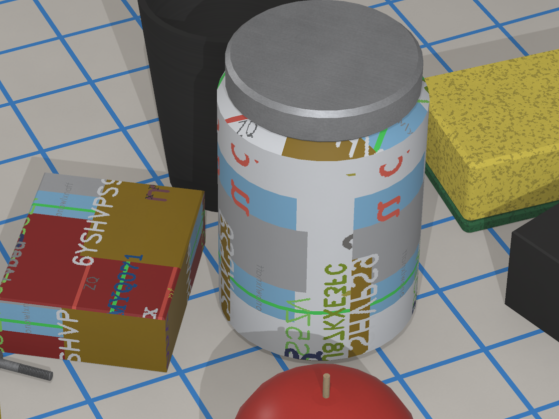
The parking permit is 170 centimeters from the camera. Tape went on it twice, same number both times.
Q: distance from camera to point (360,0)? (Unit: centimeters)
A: Approx. 113.6 centimeters
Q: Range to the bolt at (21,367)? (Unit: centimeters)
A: Approx. 92.3 centimeters
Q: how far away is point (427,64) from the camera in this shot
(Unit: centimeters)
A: Approx. 109.6 centimeters
